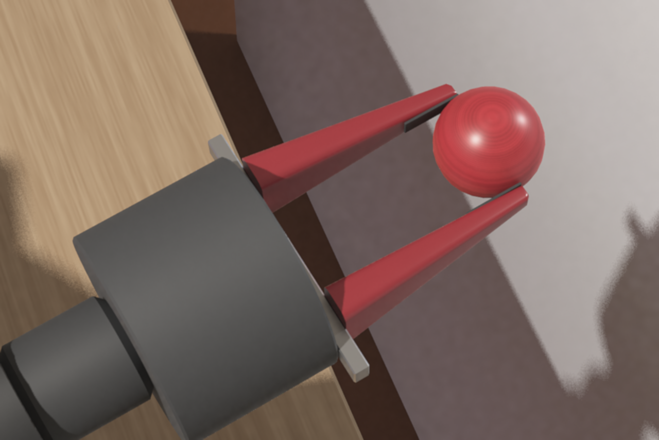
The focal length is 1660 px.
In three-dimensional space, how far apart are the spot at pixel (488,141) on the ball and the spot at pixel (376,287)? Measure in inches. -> 2.6 in
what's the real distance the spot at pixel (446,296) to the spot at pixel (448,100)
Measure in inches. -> 34.6 in
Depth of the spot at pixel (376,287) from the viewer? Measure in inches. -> 21.8 in
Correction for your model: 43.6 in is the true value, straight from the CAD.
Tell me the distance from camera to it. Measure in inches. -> 43.6 in
